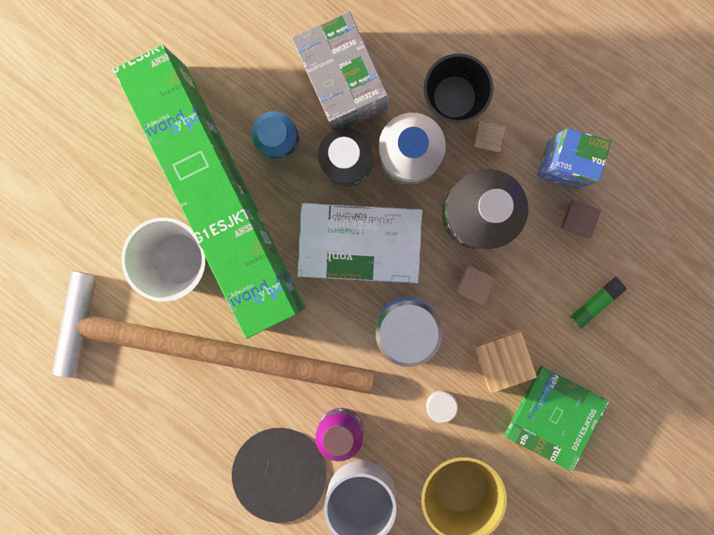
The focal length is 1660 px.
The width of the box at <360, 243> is 0.07 m.
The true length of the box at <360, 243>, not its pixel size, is 0.12 m.
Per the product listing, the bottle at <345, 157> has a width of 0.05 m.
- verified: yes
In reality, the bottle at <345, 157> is 0.05 m wide.
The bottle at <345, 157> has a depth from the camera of 1.5 m.
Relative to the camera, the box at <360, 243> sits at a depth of 1.57 m.
